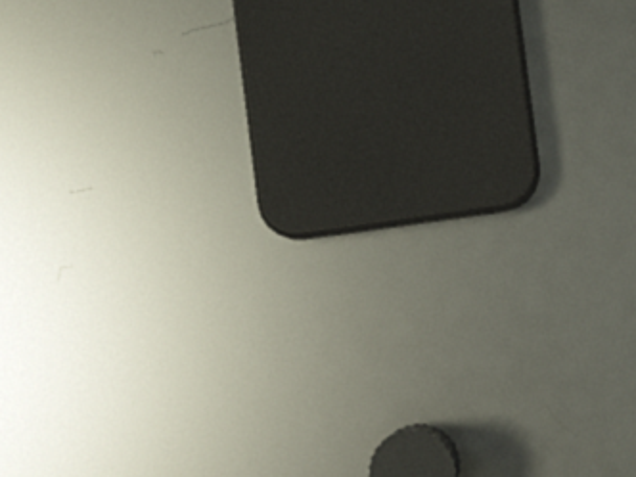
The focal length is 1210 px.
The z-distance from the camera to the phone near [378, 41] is 33.1 centimetres.
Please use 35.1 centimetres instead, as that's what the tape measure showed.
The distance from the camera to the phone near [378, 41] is 35.1 centimetres.
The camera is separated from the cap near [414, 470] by 32.5 centimetres.
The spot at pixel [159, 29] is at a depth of 37.2 centimetres.
